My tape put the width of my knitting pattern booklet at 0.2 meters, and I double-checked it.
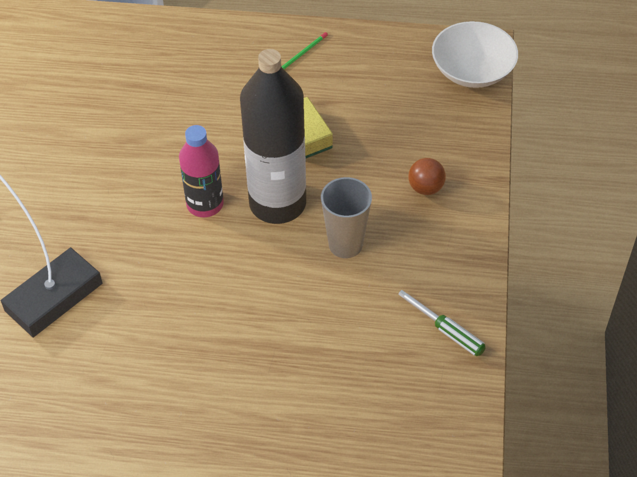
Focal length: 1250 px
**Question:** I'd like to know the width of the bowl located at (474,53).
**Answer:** approximately 0.14 meters

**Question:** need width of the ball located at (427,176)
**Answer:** approximately 0.06 meters

